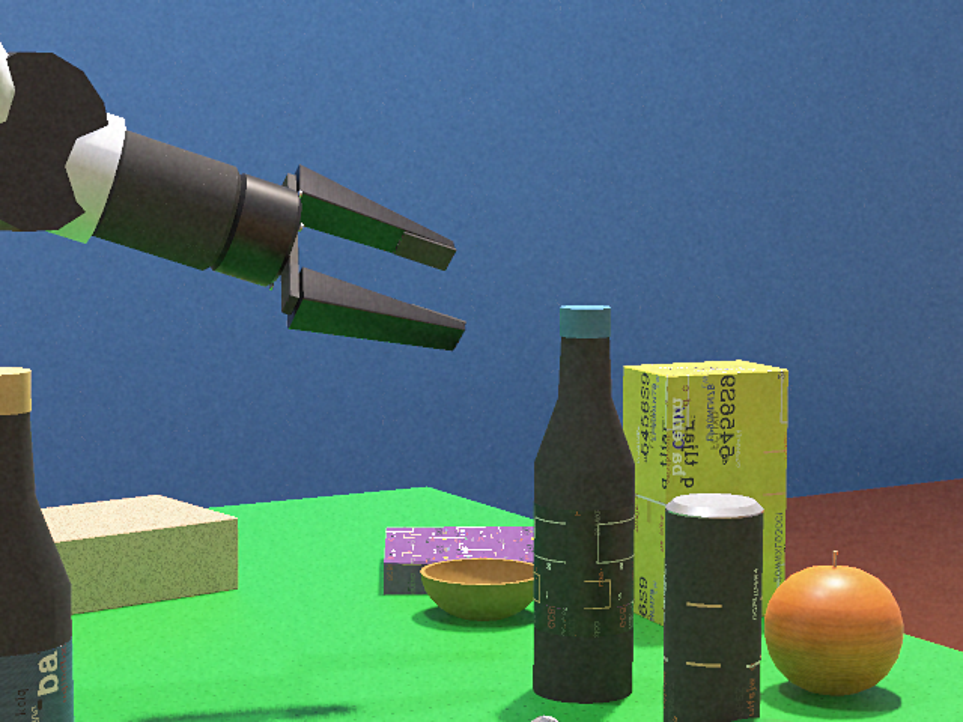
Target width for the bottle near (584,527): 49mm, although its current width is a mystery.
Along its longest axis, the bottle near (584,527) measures 233mm.
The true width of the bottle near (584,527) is 58mm.
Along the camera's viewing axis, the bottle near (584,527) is 1168mm out.
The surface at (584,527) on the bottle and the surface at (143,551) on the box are 398mm apart.
